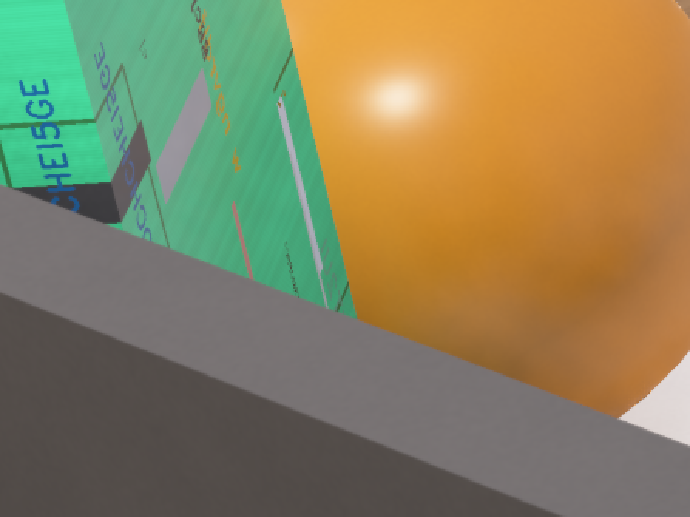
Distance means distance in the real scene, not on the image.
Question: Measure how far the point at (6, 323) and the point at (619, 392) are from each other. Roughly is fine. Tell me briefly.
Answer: Around 14 inches.

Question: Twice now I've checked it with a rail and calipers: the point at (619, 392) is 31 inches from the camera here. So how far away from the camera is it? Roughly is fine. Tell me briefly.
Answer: 31 inches, going by the figure you gave.

